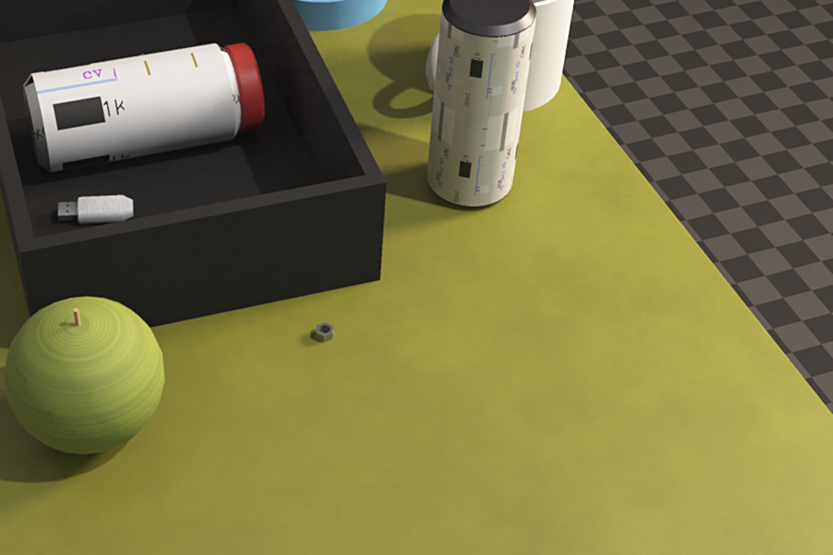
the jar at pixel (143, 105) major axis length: 5.6 inches.
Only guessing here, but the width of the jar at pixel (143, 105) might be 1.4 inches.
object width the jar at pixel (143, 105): 2.4 inches.
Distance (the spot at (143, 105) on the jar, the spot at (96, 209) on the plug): 2.7 inches.
